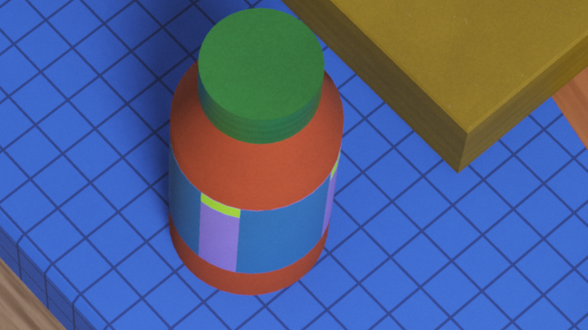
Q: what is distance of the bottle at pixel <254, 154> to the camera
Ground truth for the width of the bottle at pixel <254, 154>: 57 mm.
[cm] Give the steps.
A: Physical span = 5.7 cm (from the question)
Endpoints: (169, 148), (339, 155)
Span in the image = √((339 − 169)² + (155 − 148)²) = 170 px
Focal length ≈ 2660 px
Distance = focal length × physical span / span in the image = 2660 × 5.7 / 170 = 89.2 cm
